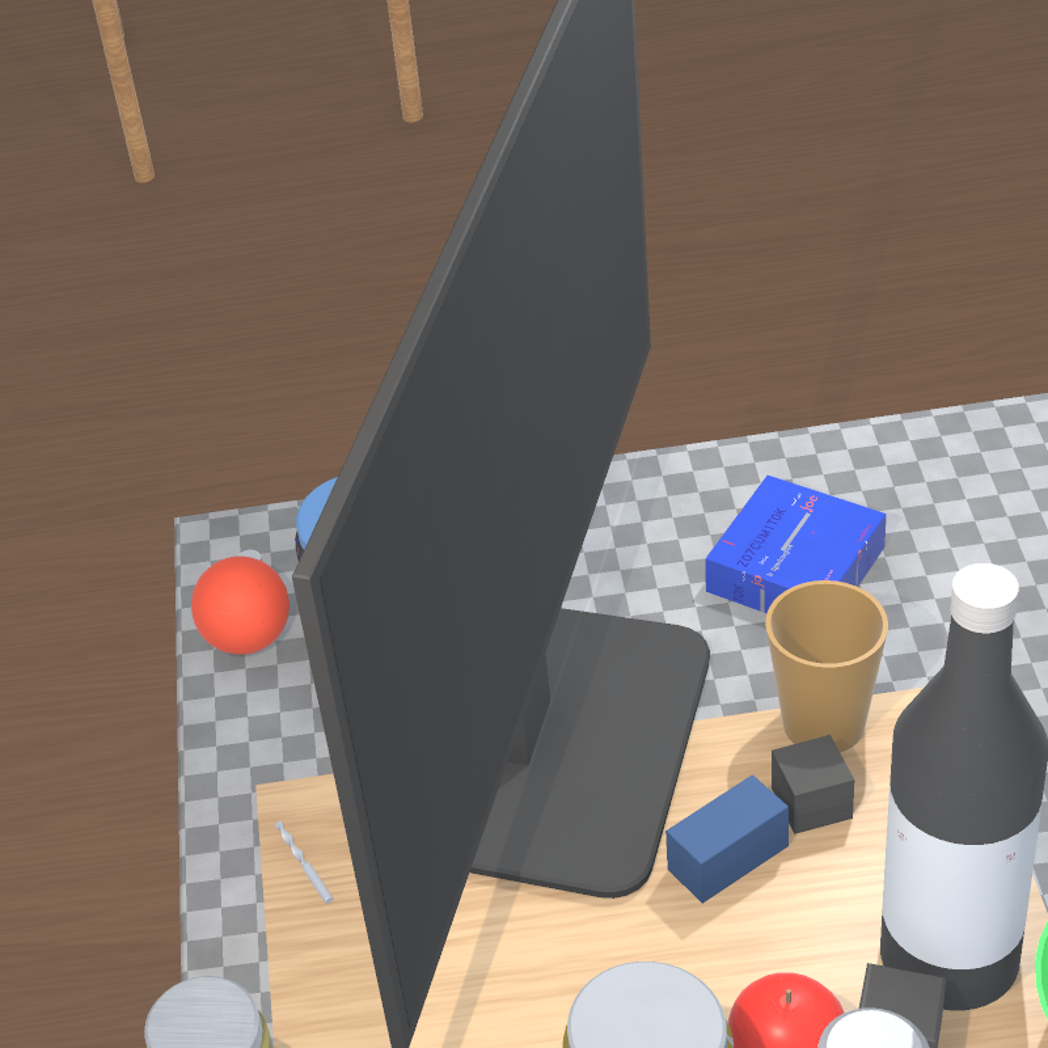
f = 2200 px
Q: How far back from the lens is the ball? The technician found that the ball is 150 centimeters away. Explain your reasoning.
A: Distance = 150.0 cm (given)
There's nothing to calculate: the depth is 150.0 cm.
